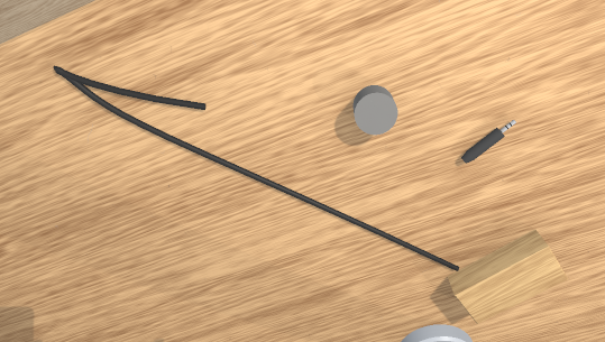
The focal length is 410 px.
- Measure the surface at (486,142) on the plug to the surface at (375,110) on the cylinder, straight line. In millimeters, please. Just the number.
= 102
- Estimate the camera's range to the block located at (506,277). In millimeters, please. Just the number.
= 364
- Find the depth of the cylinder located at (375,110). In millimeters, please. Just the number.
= 313
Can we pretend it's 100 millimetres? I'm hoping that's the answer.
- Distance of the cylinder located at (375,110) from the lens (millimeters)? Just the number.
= 313
